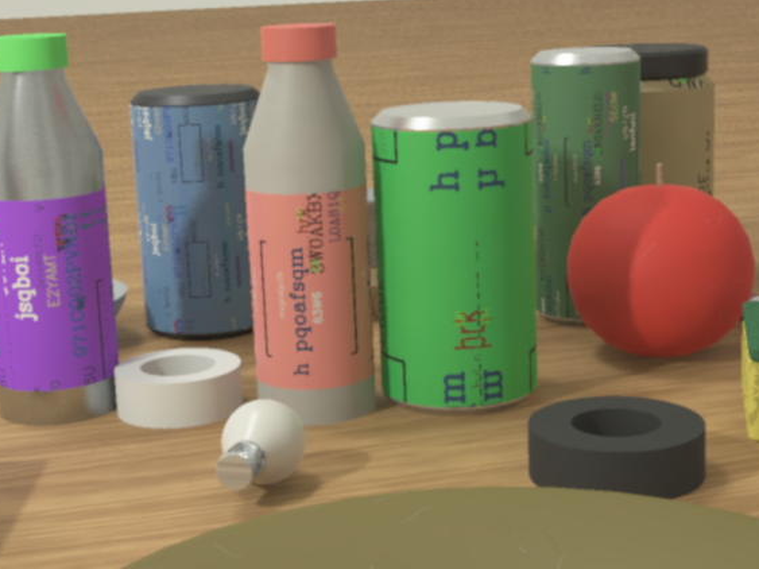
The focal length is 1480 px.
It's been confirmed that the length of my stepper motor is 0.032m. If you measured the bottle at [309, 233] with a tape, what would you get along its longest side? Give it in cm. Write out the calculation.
Distance ≈ 58.8 cm
Edges: (298, 25), (318, 423)
Apparent size = sqrt((318 - 298)^2 + (423 - 25)^2) = 399 px
Real size = distance * apparent size / focal length = 58.8 * 399 / 1480 = 15.9 cm
